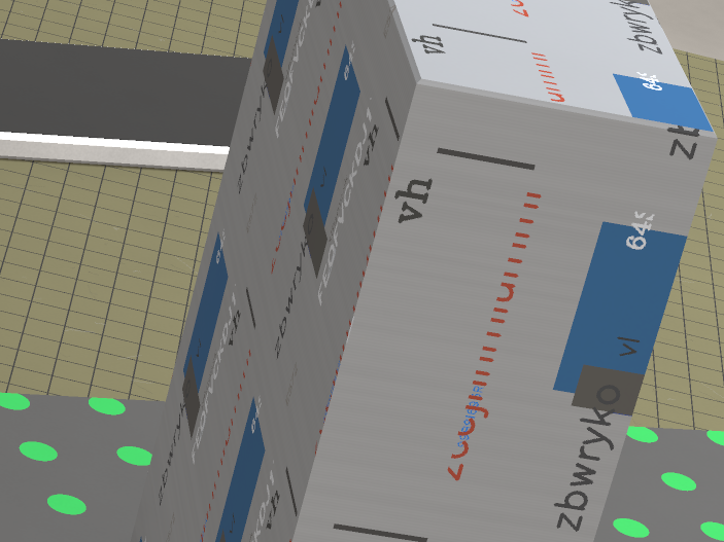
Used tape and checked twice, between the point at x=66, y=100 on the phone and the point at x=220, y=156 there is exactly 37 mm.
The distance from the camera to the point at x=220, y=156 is 870 mm.
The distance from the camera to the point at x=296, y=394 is 568 mm.
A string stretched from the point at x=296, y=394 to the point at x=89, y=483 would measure 163 mm.
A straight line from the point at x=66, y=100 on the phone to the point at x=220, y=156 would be 37 mm long.
